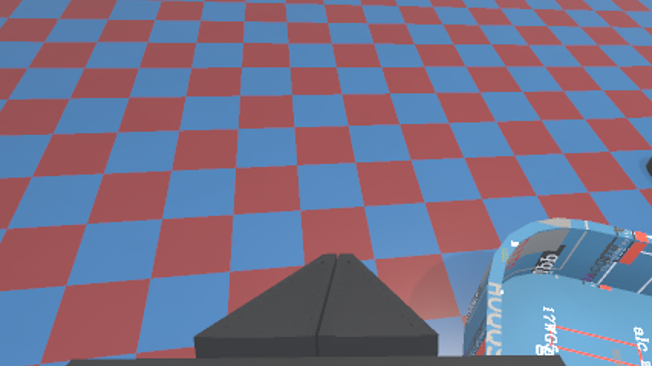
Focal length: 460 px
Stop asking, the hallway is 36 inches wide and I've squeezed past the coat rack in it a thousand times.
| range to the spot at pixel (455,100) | 18 inches |
